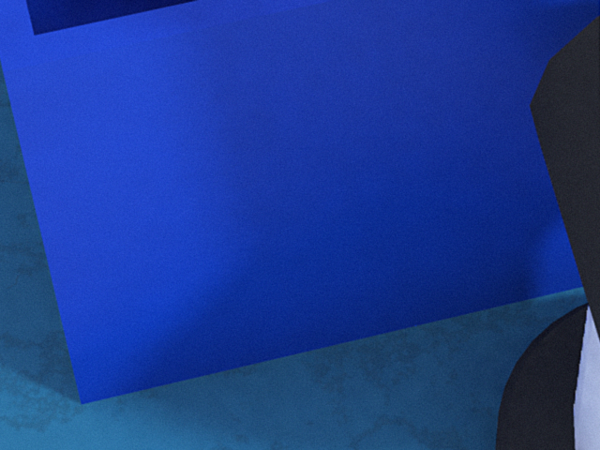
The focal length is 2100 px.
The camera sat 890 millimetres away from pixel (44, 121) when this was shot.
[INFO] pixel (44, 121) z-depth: 890 millimetres.
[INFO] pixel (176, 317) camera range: 1034 millimetres.
